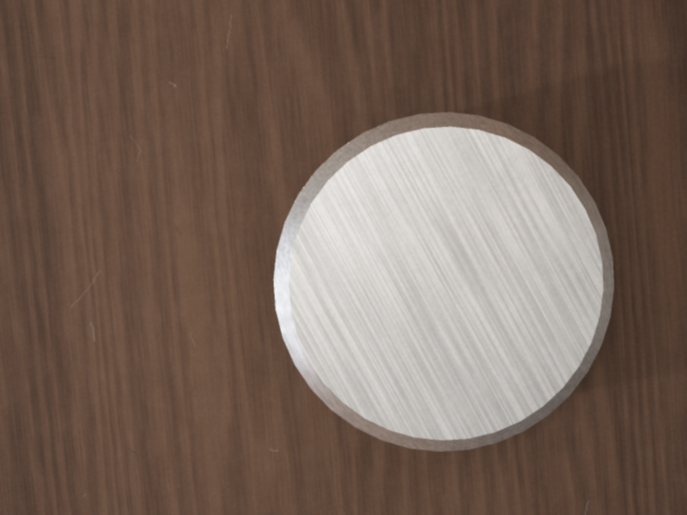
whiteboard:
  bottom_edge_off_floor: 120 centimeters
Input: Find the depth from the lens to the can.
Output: about 19 centimeters
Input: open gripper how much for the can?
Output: about 8 centimeters
